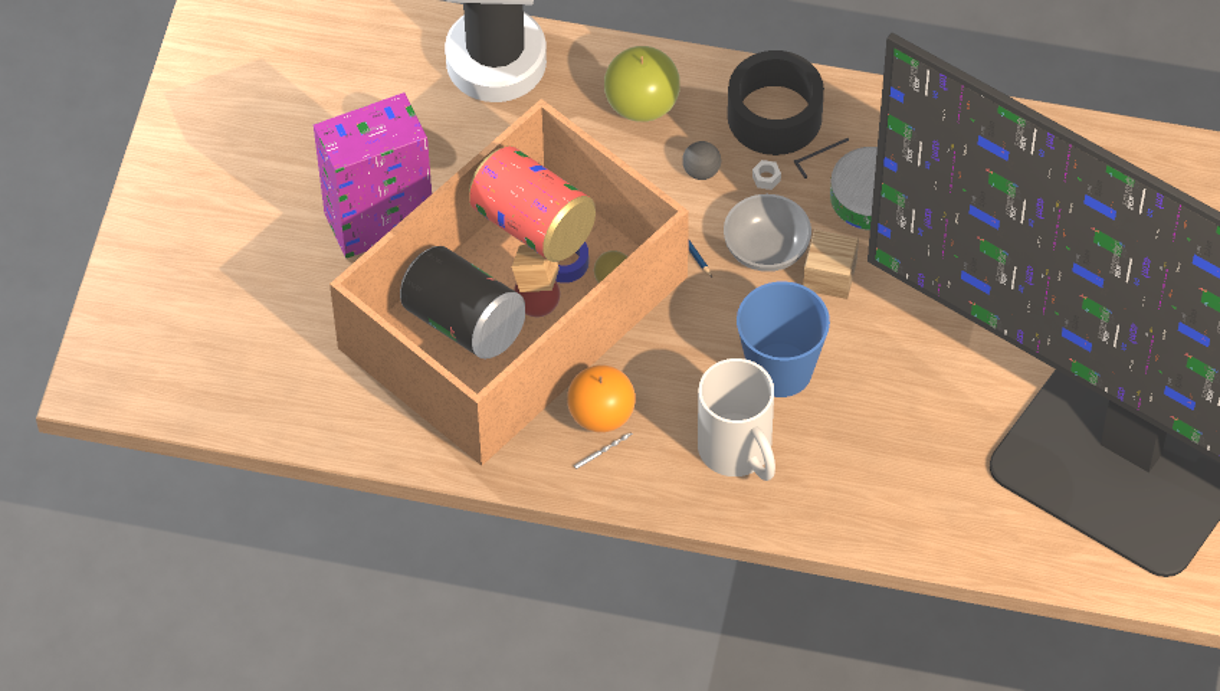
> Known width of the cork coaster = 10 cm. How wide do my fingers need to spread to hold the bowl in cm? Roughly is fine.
Somewhere near 9 cm.
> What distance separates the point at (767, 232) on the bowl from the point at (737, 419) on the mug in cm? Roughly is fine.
~22 cm
